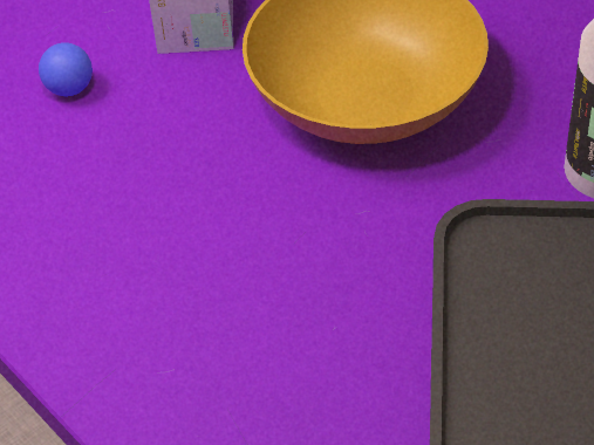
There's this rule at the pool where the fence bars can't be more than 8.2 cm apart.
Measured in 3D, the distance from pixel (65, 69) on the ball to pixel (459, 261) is 32.7 cm.
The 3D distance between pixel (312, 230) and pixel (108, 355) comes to 16.7 cm.
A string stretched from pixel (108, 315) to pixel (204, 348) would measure 7.1 cm.
